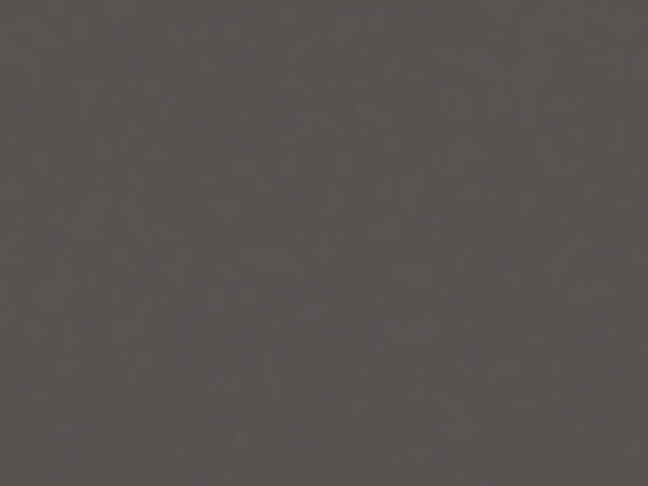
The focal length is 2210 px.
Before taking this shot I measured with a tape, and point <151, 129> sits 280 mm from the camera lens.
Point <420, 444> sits 309 mm from the camera.
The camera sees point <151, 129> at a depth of 280 mm.
